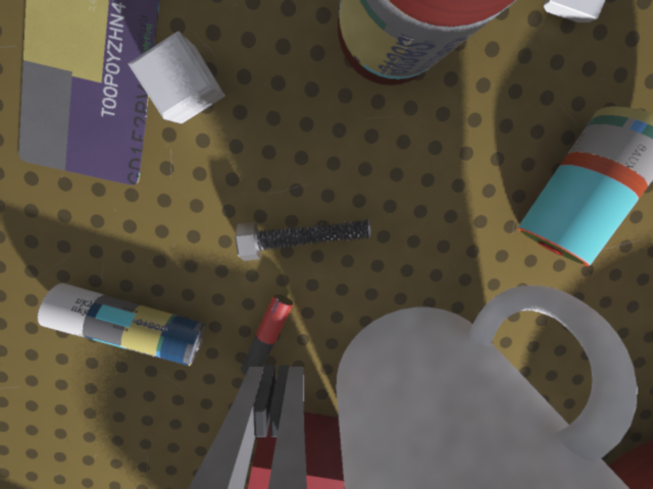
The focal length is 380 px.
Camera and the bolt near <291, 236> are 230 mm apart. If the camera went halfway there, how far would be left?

115 mm

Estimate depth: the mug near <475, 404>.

~157 mm

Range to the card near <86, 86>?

~221 mm

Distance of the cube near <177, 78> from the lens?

~194 mm

